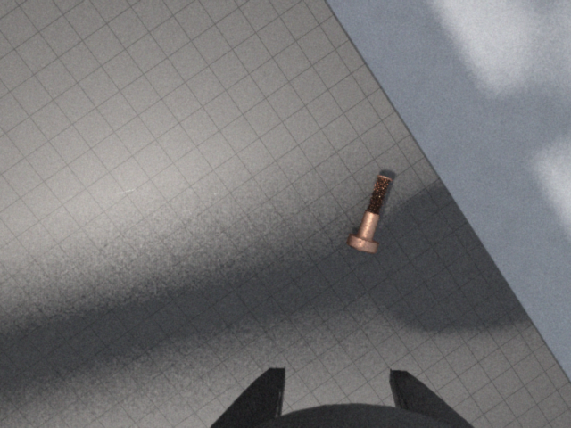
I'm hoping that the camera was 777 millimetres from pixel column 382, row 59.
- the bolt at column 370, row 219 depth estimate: 256 millimetres
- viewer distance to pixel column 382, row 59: 937 millimetres
